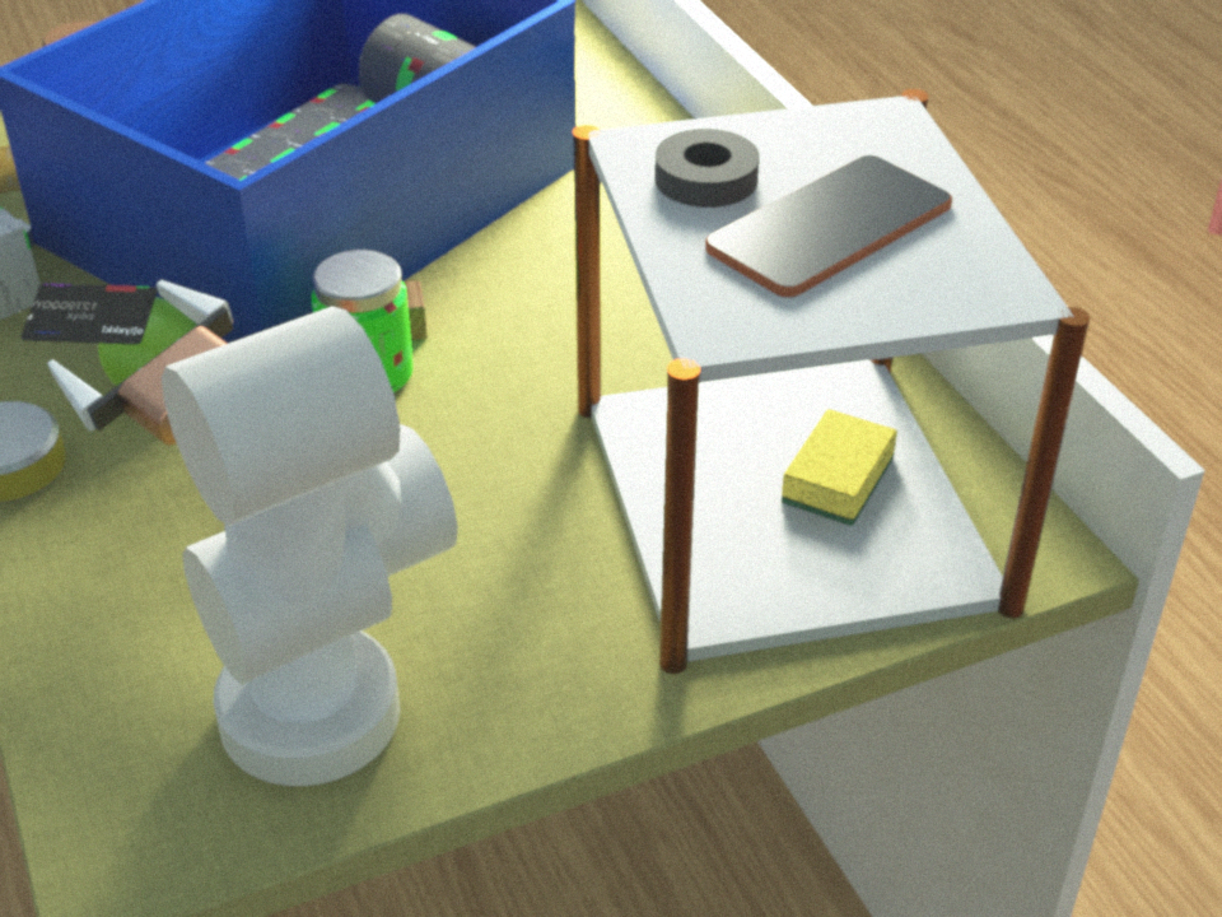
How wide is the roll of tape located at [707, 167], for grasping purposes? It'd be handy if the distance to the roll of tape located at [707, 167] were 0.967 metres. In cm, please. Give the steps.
Distance ≈ 111.4 cm
Edges: (654, 168), (759, 168)
Size in pixels = 759 − 654 = 105 px
Focal length ≈ 1710 px
Physical size = distance × size in pixels / focal length = 111.4 × 105 / 1710 = 6.8 cm
